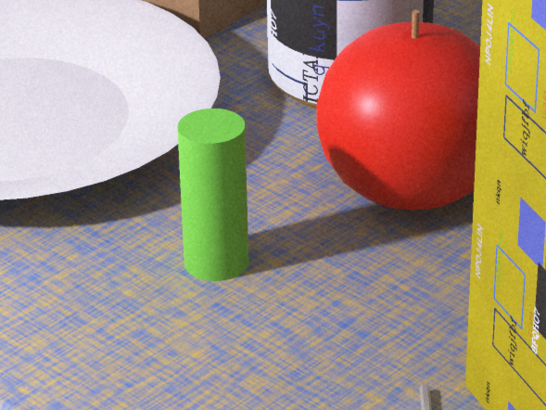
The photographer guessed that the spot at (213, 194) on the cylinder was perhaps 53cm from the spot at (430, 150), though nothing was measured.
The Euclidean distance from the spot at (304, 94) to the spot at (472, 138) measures 10.9cm.
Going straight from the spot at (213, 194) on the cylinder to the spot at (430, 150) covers 7.8cm.
